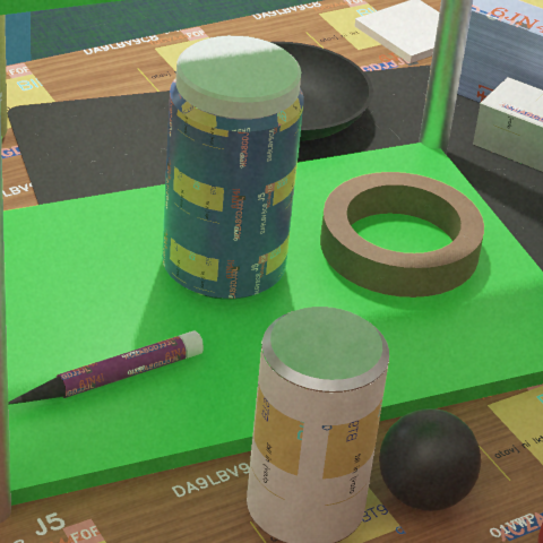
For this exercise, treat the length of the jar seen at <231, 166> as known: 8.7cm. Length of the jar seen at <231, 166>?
8.7cm.
